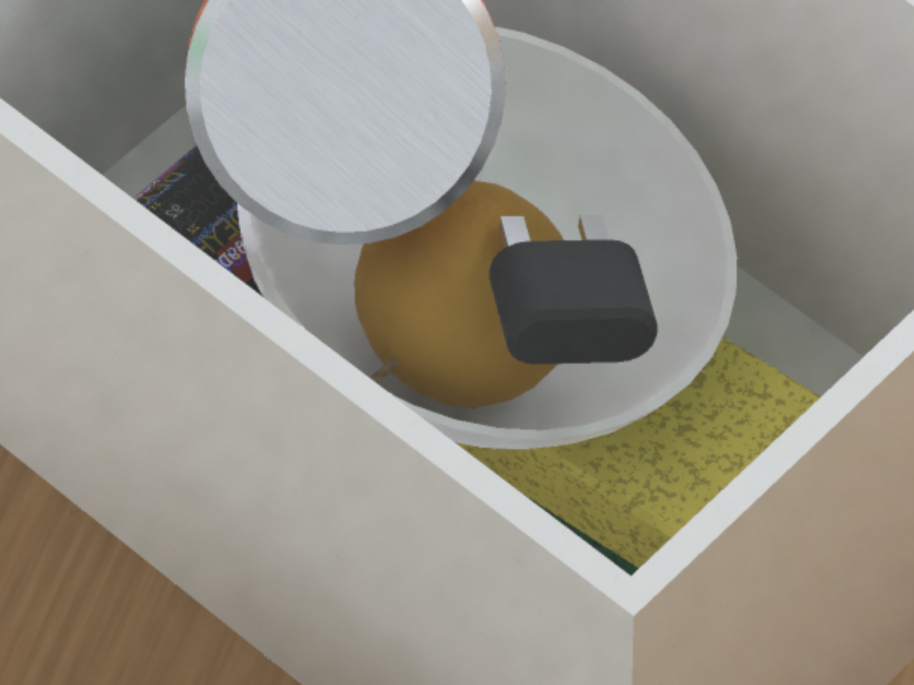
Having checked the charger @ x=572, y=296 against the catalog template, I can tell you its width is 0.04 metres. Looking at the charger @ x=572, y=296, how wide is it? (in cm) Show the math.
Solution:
Real size: about 4.0 cm (your figure)
So the width is 4.0 cm.
